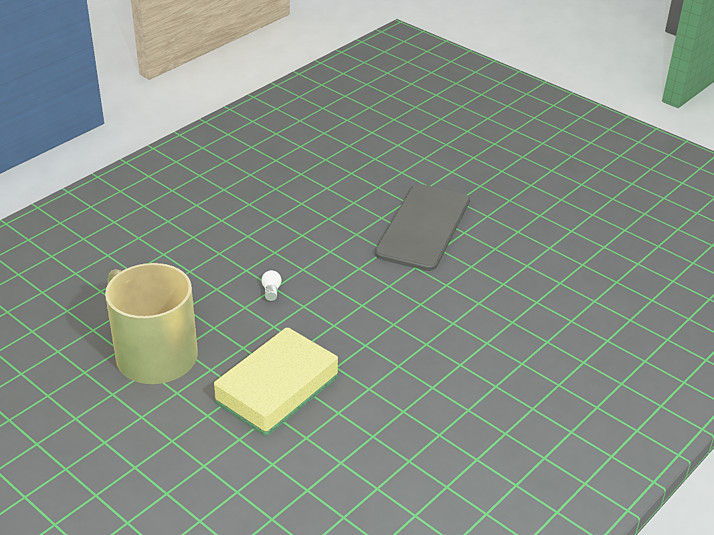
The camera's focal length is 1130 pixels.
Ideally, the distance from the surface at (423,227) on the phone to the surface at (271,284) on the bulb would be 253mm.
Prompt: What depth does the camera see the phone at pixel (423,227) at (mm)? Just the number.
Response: 1381

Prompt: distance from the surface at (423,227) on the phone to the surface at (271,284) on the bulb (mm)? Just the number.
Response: 218

